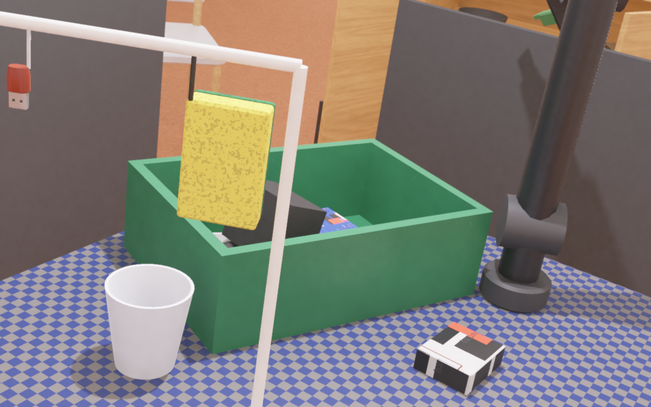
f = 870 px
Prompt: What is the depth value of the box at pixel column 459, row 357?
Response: 0.948 meters

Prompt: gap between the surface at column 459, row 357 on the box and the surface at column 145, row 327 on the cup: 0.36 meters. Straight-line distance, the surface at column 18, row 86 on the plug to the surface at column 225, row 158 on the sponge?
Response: 0.152 meters

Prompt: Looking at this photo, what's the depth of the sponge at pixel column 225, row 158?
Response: 0.621 meters

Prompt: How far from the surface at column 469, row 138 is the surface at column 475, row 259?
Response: 0.59 meters

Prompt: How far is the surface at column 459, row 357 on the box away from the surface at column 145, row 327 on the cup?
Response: 0.36 meters

